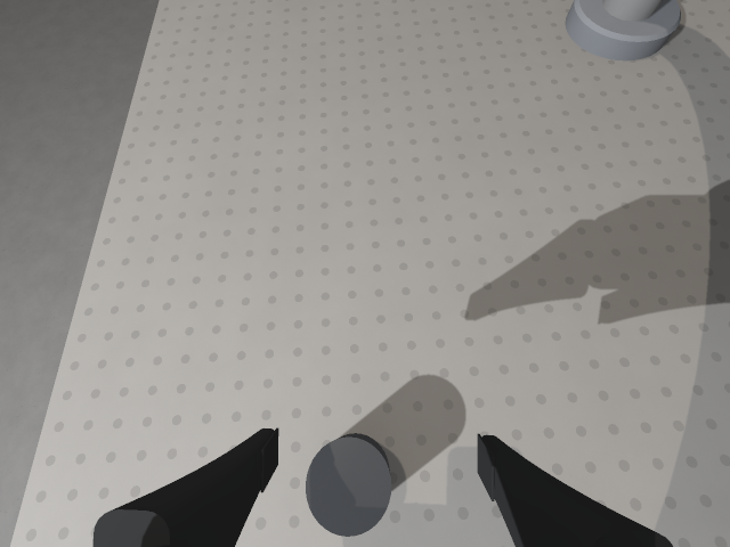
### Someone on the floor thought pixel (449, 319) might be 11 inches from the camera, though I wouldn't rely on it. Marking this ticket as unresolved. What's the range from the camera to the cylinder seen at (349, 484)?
6.4 inches

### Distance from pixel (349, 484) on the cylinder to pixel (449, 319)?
4.6 inches

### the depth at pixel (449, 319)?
9.1 inches

